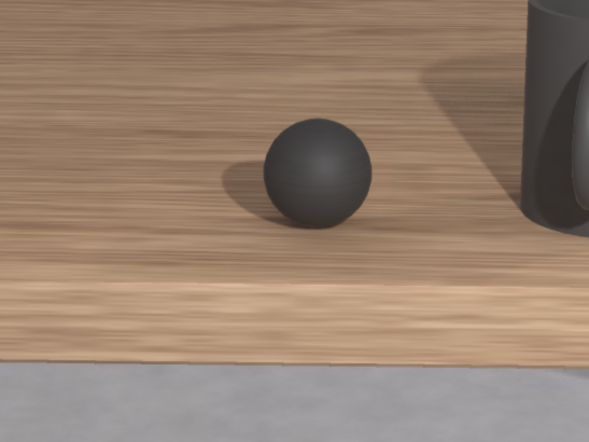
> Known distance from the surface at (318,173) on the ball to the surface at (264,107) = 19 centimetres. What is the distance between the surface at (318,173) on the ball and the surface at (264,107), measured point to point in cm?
19 centimetres.
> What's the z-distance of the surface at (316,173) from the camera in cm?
Around 92.3 centimetres.
